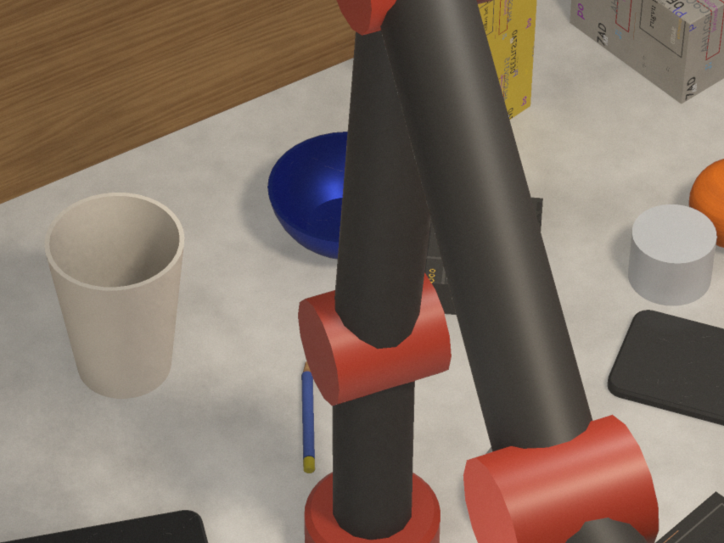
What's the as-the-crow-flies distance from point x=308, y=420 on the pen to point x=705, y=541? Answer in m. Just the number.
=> 0.3
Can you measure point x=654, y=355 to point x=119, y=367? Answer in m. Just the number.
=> 0.3
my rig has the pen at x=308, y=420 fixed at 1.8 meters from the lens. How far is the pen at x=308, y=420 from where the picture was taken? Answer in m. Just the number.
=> 1.8
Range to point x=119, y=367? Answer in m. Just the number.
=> 1.8
